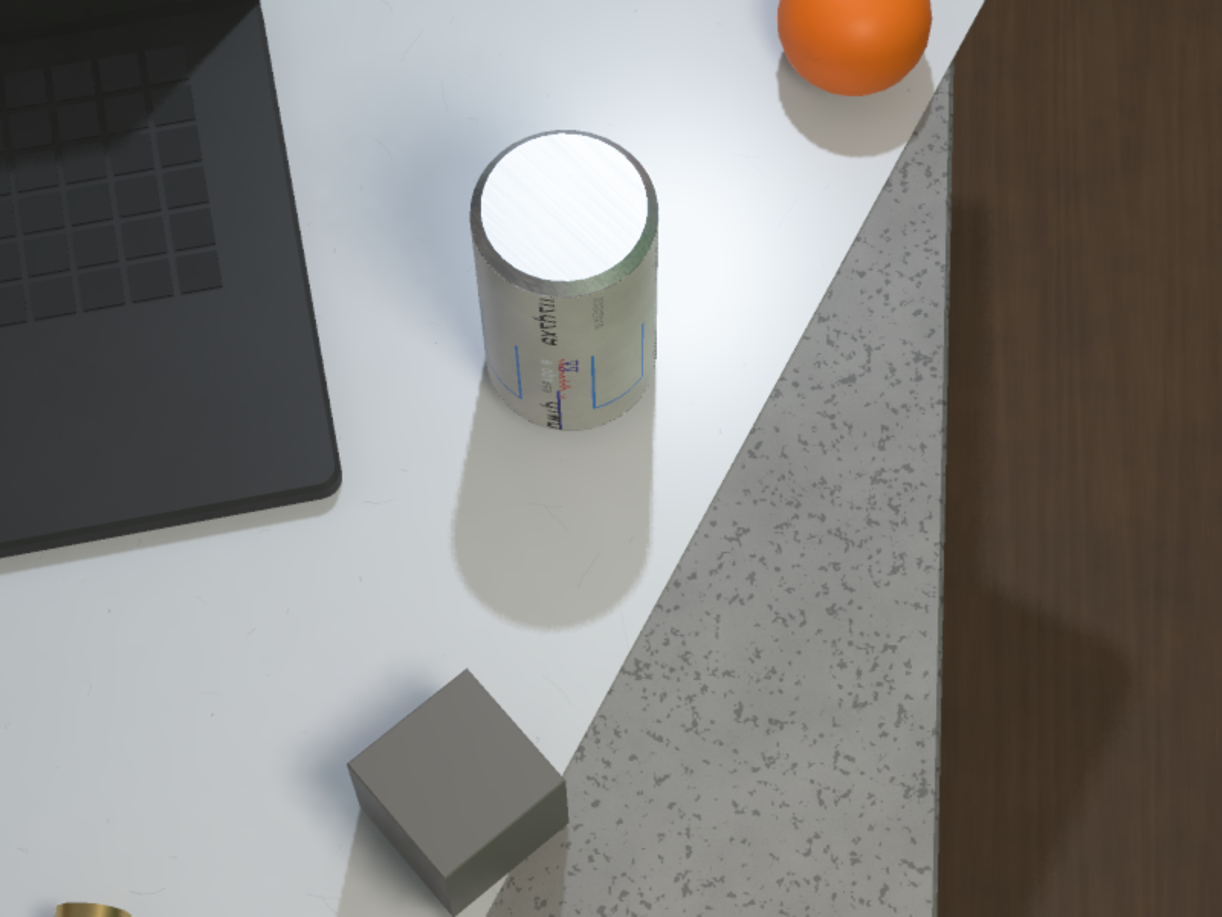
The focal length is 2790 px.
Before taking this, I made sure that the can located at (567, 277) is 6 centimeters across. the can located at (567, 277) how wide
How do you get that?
Real size ≈ 6.0 cm, as given
No estimate is needed, so the answer is 6.0 cm.
